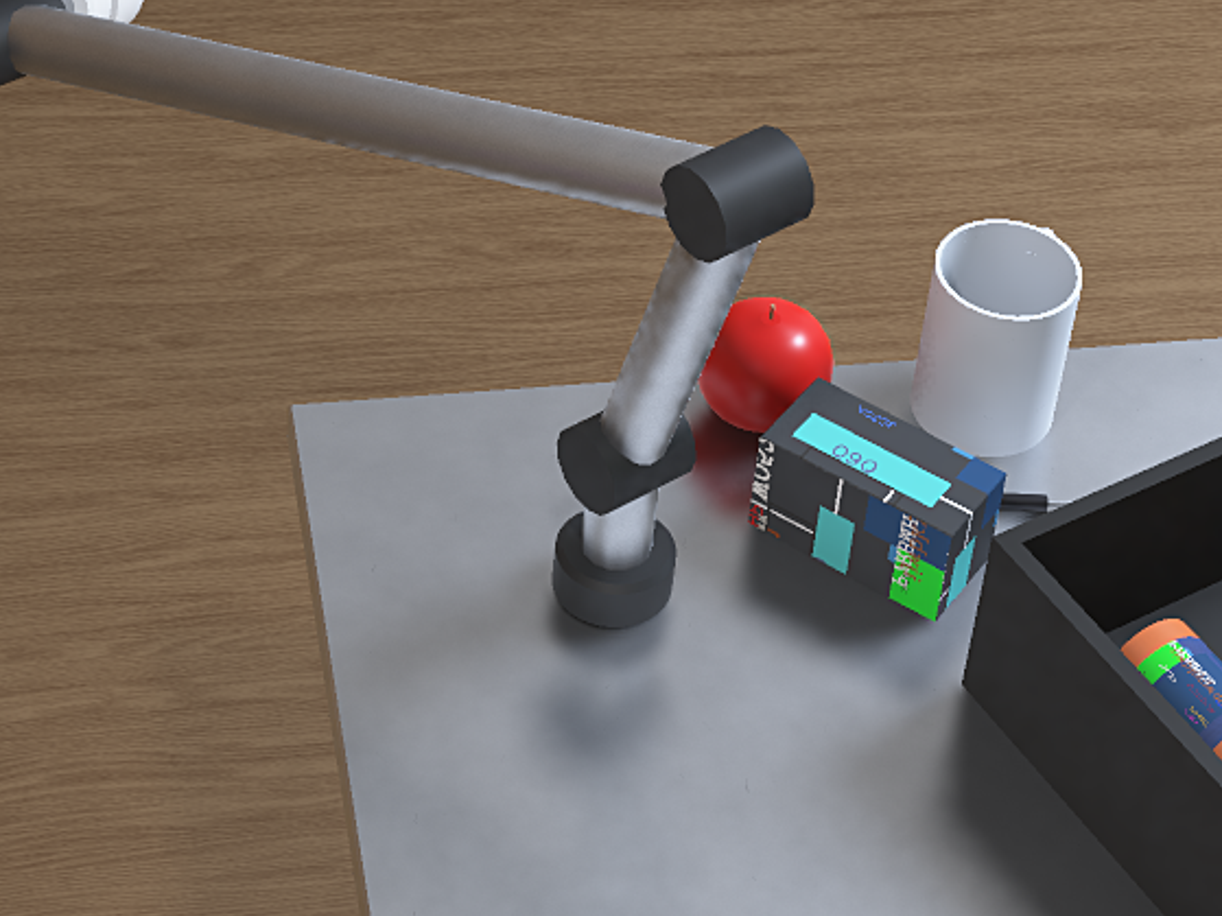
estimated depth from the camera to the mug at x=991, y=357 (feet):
6.9
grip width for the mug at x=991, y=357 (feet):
0.3
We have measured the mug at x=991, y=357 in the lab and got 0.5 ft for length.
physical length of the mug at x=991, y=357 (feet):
0.5
